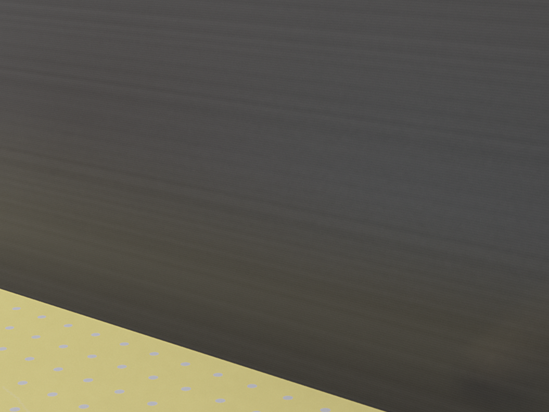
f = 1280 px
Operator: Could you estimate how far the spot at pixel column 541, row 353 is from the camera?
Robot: 0.308 metres
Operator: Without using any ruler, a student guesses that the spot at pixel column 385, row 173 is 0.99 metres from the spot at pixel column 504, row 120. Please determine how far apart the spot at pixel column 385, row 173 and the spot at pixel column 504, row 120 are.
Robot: 0.038 metres
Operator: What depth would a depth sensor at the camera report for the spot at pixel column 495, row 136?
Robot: 0.304 metres
